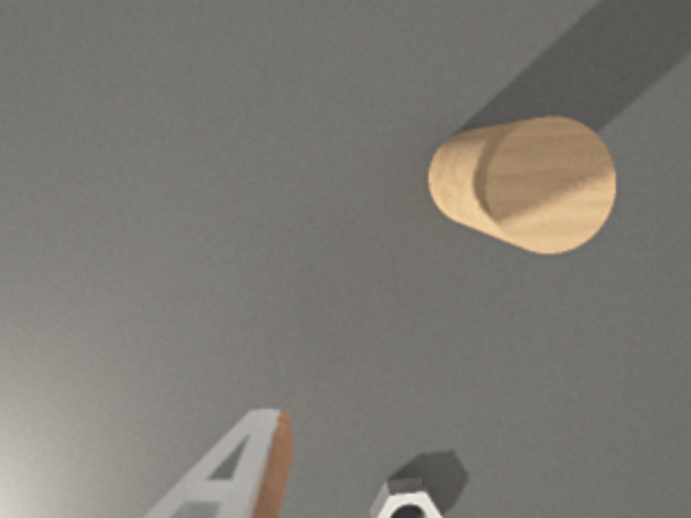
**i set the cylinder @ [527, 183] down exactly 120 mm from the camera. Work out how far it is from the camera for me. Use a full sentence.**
Along the camera's viewing axis, the cylinder @ [527, 183] is 120 mm out.

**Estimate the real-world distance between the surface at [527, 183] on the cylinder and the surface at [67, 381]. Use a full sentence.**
As the crow flies, the surface at [527, 183] on the cylinder to the surface at [67, 381] is 128 mm.

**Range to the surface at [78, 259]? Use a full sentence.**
The camera sees the surface at [78, 259] at a depth of 174 mm.

